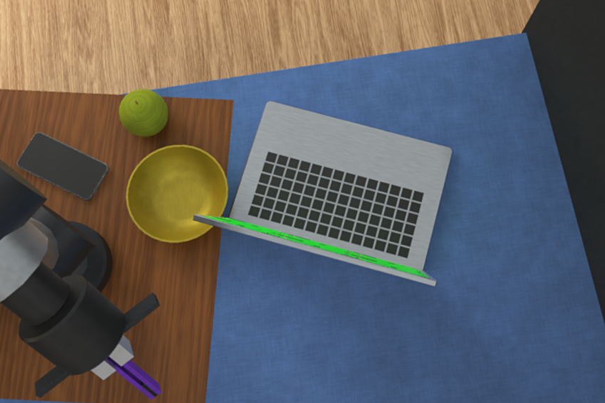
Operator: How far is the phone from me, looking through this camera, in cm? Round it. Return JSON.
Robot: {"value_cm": 104}
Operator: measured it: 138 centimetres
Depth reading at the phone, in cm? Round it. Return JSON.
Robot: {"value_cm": 138}
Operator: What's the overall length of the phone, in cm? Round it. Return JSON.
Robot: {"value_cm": 19}
